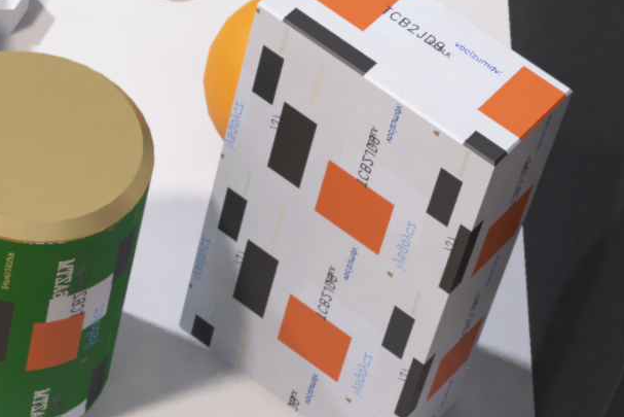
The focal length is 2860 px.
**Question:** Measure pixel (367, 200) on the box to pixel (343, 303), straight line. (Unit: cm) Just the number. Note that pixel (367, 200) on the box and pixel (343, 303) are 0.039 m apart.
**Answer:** 3.9

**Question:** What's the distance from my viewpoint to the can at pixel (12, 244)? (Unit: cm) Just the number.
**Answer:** 67

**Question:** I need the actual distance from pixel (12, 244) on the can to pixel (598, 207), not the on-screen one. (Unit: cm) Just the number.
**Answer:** 15.5

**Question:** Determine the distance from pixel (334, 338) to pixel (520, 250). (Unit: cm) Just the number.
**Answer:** 9.8

